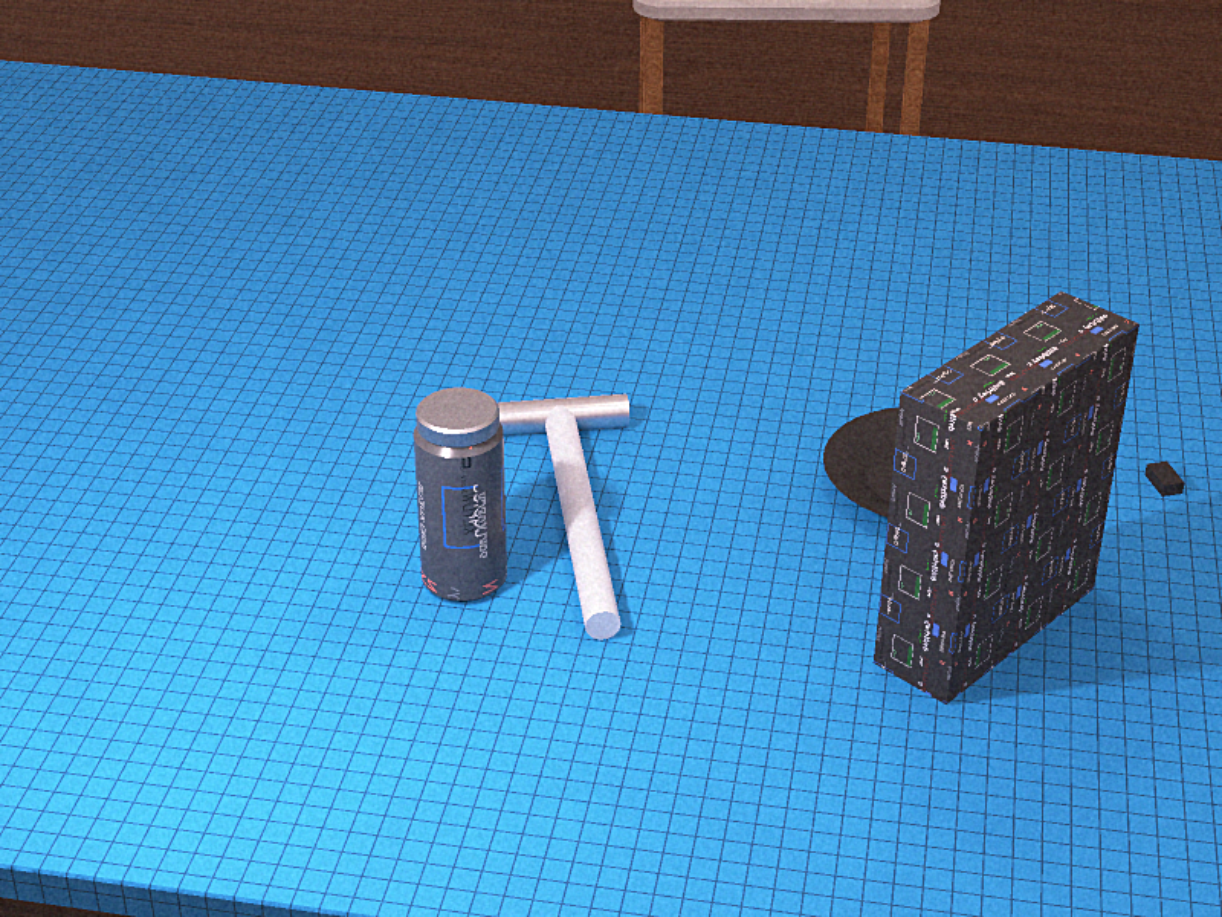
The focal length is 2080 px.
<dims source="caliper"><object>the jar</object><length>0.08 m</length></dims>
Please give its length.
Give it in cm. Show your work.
True span = 8.0 cm, as given
There's nothing to calculate: the length is 8.0 cm.
